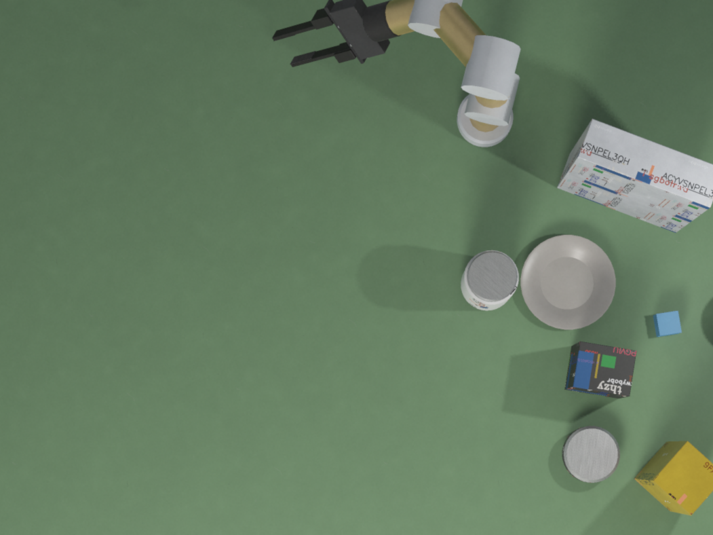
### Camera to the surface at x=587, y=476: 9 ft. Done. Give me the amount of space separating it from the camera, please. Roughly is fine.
9 ft

